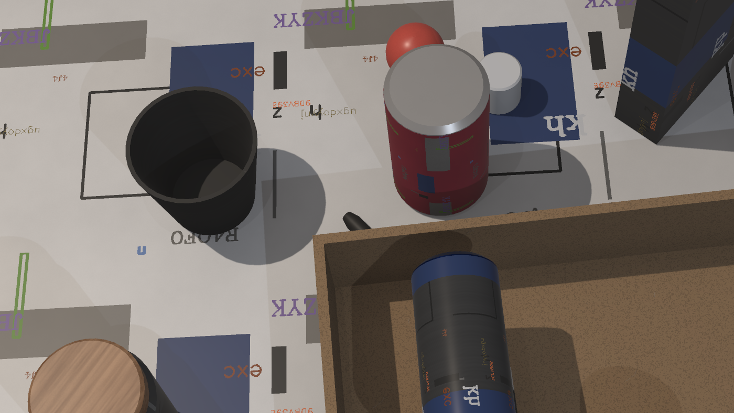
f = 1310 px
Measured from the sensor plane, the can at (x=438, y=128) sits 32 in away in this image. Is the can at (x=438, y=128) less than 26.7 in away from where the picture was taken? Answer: no
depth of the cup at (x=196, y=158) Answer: The depth is 37.3 in.
